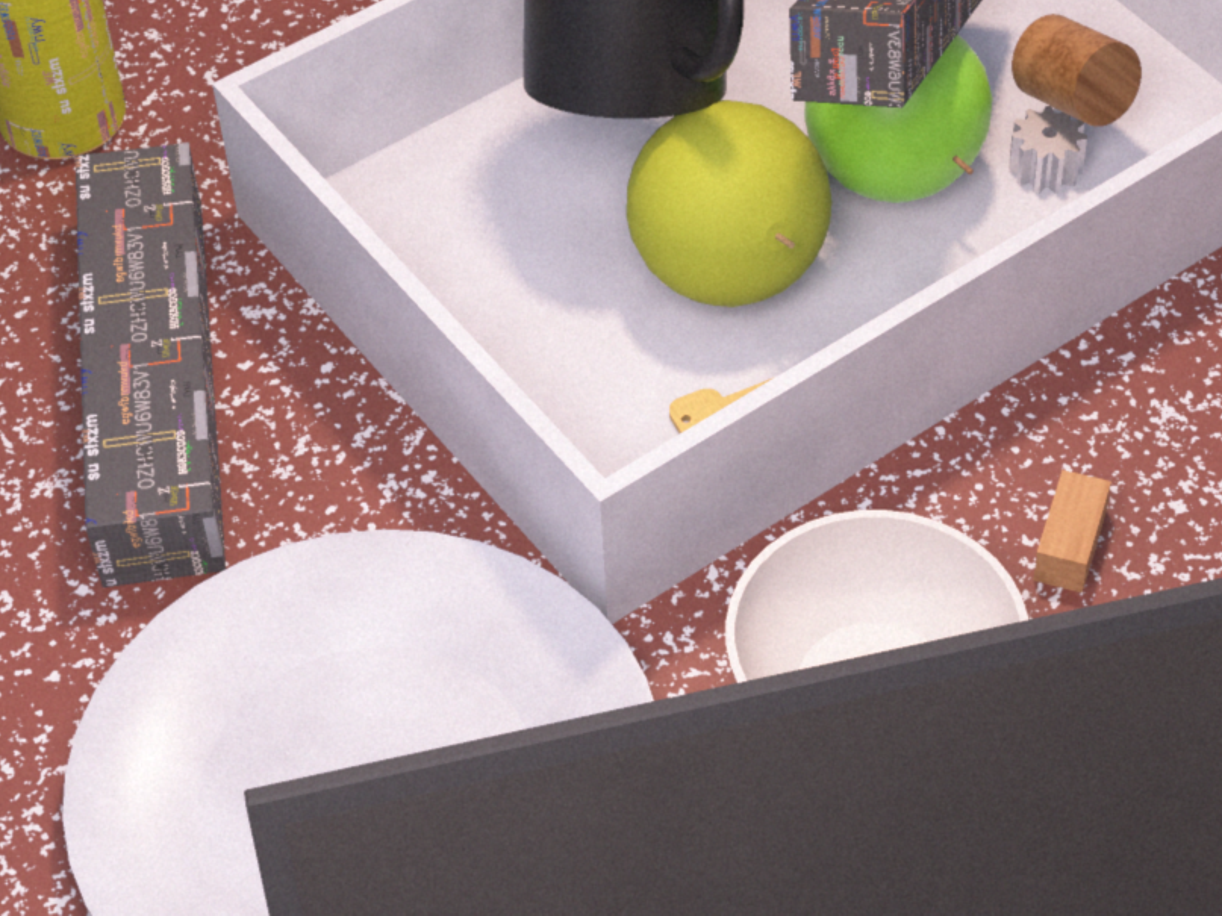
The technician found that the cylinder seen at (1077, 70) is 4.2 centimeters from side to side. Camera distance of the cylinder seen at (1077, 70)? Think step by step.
Physical size = 4.2 cm (given)
Endpoints: (1058, 108), (1095, 30)
Size in the image = √((1095 − 1058)² + (108 − 30)²) = 86 px
Focal length ≈ 2890 px
Depth = focal length × physical size / size in the image = 2890 × 4.2 / 86 = 141.1 cm
